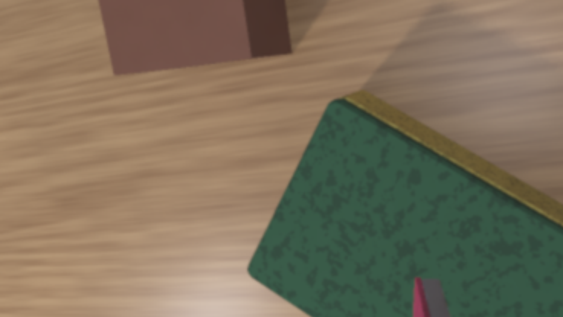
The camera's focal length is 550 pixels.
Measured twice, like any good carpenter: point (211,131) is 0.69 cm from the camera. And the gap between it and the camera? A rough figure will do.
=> About 23 cm, going by the photo. Is 0.69 cm a typo?
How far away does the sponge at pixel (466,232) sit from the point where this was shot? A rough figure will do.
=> About 16 cm from the camera.
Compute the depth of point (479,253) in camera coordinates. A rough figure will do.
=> Roughly 16 cm.
